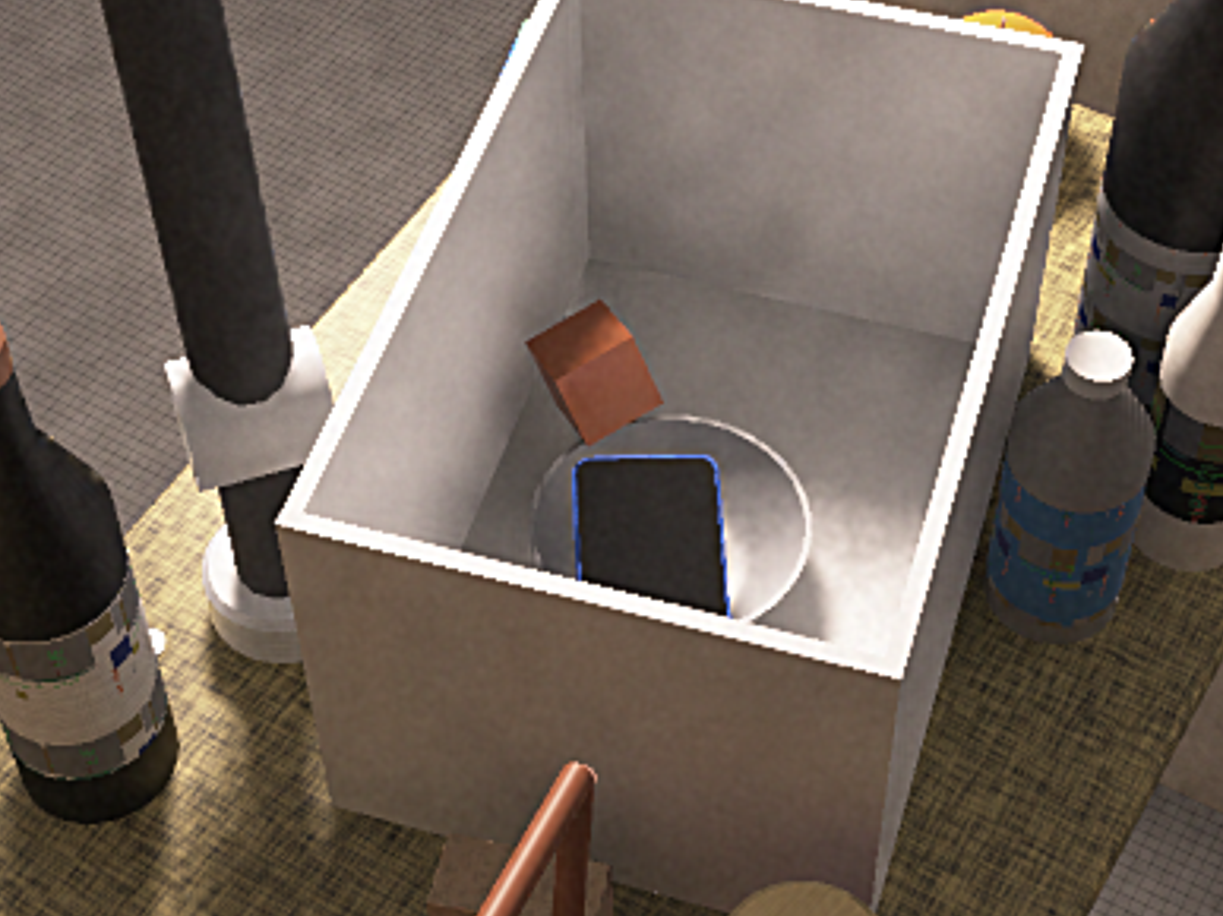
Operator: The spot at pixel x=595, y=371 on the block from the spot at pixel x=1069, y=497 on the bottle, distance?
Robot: 0.249 m
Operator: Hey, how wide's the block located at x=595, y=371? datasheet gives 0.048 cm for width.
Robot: Roughly 0.048 m. The 0.048 cm figure must have the wrong number or unit.
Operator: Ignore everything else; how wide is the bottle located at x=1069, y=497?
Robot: 0.064 m
